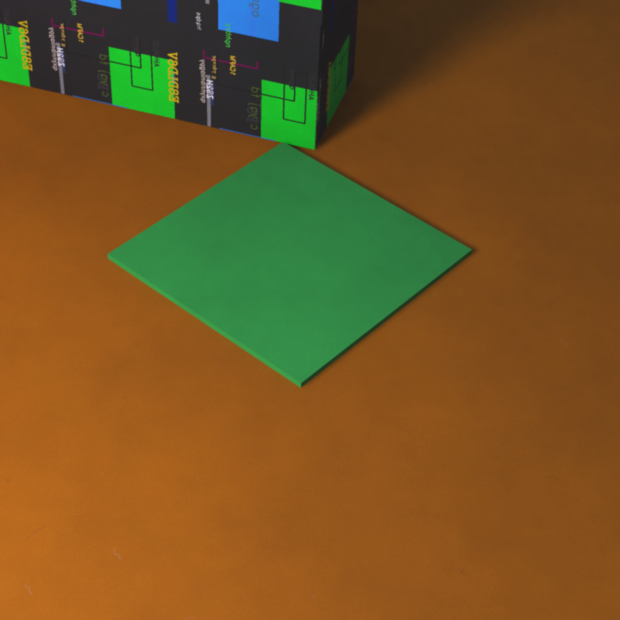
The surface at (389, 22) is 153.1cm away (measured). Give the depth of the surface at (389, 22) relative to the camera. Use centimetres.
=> 153.1cm, going by the figure you gave.
